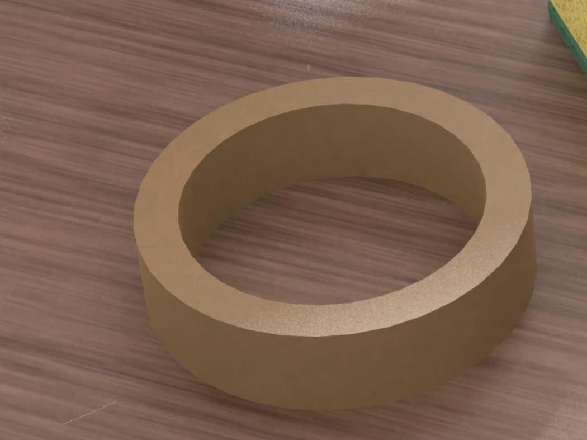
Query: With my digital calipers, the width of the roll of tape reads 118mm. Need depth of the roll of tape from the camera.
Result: In camera coordinates, the roll of tape has a depth of 1072mm.
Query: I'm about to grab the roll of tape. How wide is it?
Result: The width of the roll of tape is 118mm.
